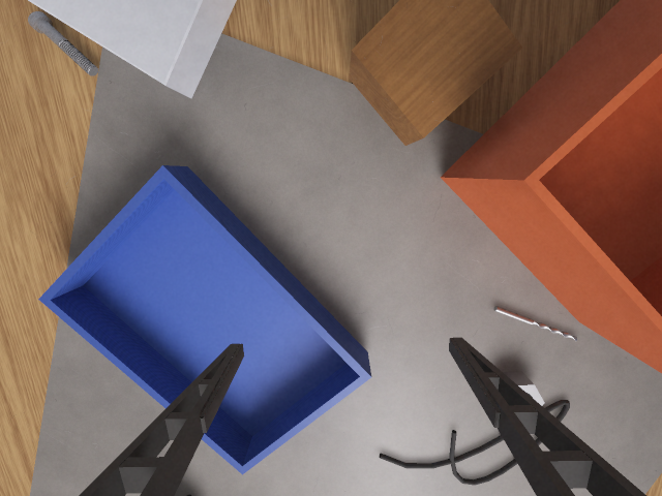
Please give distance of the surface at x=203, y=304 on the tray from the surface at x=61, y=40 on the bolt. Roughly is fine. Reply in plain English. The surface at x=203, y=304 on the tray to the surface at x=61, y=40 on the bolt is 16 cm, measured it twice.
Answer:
It comes to 16 cm.
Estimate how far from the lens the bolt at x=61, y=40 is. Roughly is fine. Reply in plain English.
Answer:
The depth is 16 cm.
